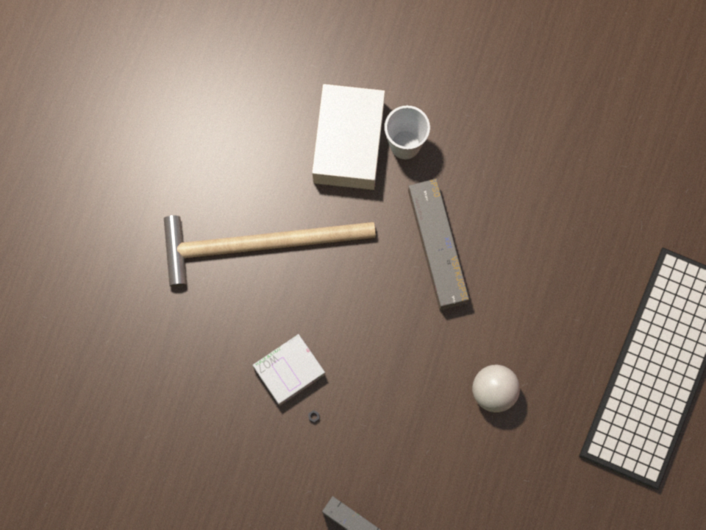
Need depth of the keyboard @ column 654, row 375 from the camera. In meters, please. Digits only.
2.25
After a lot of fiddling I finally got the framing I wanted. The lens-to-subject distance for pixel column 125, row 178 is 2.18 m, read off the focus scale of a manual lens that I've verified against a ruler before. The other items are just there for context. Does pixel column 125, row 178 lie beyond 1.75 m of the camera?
Yes.
